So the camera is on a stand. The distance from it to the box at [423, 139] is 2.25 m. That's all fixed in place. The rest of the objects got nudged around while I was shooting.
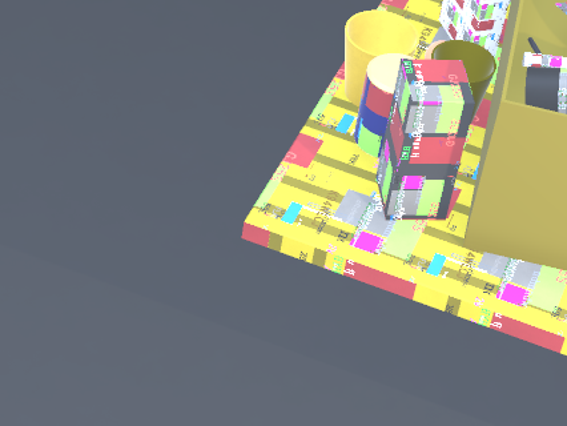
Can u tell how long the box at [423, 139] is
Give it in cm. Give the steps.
Distance from the camera = 225.0 cm, as given
Edge pixels: (408, 219), (442, 60)
Apparent size = √((442 − 408)² + (219 − 60)²) = 163 px
Focal length ≈ 1790 px
Real size = distance from the camera × apparent size / focal length = 225.0 × 163 / 1790 = 20.5 cm
